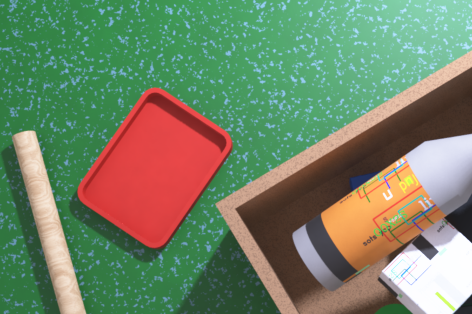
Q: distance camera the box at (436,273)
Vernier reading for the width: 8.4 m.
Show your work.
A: 8.4 m can't be right, so I'll go by the picture.
Real span ~ 8.4 cm
Edge pixels: (405, 305), (468, 240)
Span in the image = sqrt((468 - 405)**2 + (305 - 240)**2) = 91 px
Focal length ~ 1060 px
Depth = focal length * real span / span in the image = 1060 * 8.4 / 91 = 97.8 cm
